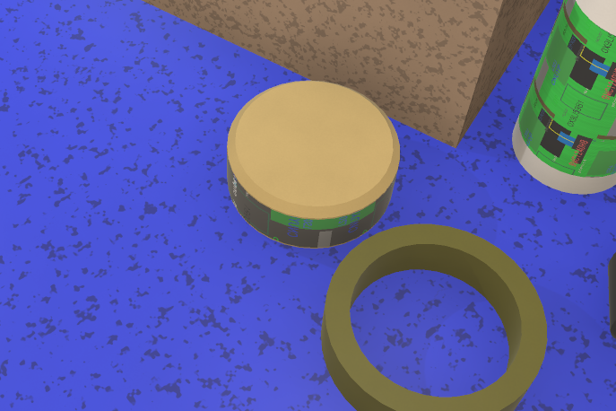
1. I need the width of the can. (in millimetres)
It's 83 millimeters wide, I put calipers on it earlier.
83 millimeters
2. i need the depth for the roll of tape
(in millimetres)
460 millimeters
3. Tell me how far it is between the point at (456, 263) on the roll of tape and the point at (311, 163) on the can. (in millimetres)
84 millimeters
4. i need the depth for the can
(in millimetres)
465 millimeters
